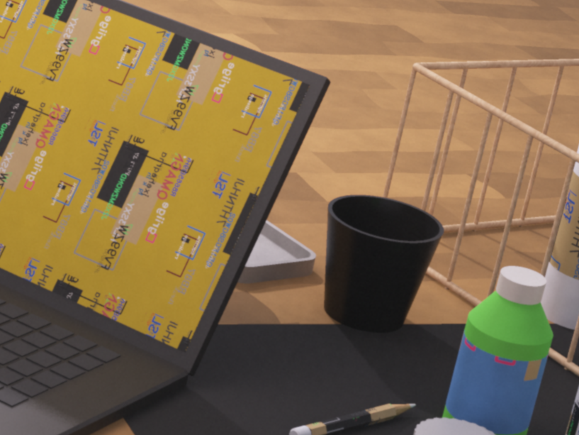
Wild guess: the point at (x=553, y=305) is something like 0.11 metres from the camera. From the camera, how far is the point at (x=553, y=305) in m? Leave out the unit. 1.51
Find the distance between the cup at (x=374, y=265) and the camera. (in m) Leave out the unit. 1.4
